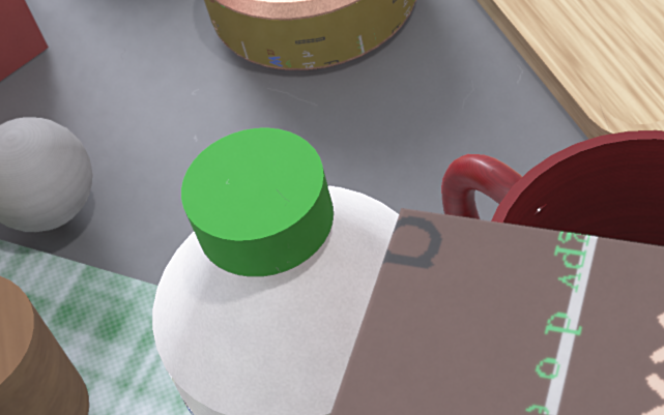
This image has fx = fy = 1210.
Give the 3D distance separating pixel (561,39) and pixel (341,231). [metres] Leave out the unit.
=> 0.223
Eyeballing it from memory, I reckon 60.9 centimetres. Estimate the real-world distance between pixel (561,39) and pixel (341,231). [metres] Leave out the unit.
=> 0.223
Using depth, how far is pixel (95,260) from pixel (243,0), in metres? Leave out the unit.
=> 0.109
